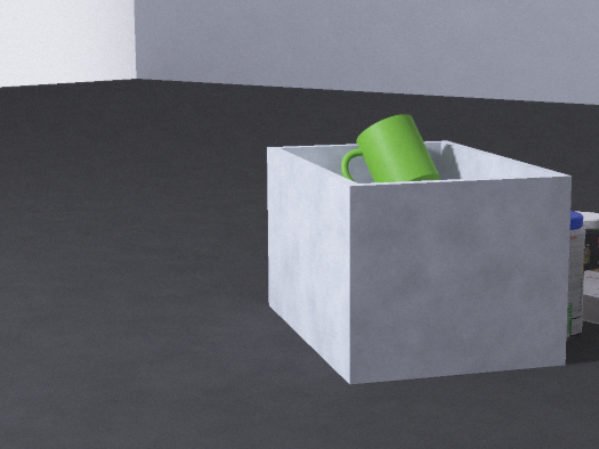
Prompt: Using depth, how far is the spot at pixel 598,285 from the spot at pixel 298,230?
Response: Just about 43 cm.

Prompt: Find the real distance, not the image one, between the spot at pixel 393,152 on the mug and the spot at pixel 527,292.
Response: Approximately 31 cm.

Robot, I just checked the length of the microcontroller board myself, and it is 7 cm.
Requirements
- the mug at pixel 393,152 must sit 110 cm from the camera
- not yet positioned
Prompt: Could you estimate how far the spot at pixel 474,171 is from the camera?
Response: I'd estimate 163 cm.

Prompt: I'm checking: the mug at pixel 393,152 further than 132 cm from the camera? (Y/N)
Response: Y.

